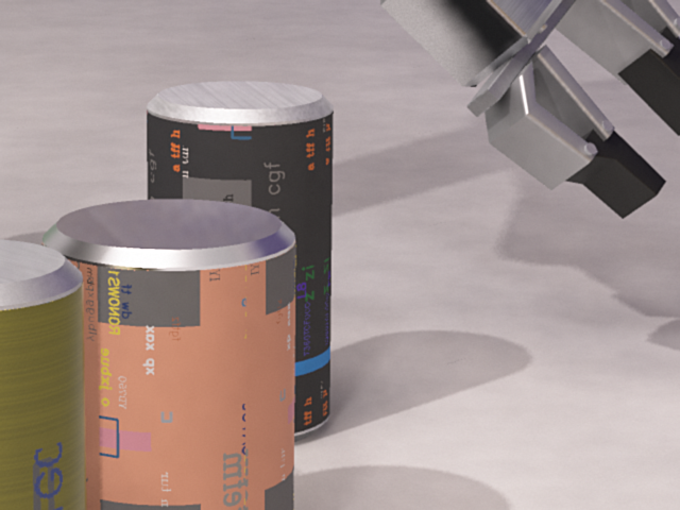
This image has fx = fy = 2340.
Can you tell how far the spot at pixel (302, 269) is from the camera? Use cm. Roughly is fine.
82cm
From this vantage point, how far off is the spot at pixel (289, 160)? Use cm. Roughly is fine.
81cm
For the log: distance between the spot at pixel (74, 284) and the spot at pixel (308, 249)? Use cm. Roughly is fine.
29cm
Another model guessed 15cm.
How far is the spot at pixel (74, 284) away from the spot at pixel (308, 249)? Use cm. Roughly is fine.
29cm
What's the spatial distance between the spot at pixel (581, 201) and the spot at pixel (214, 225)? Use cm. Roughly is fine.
57cm
